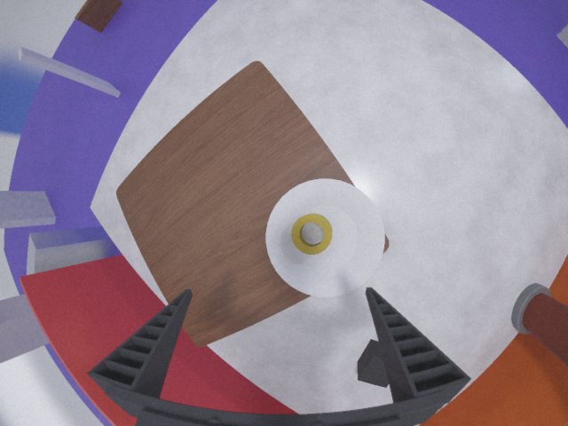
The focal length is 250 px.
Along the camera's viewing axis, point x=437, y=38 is 11 inches out.
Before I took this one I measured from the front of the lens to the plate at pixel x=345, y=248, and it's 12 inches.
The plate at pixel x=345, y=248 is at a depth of 12 inches.
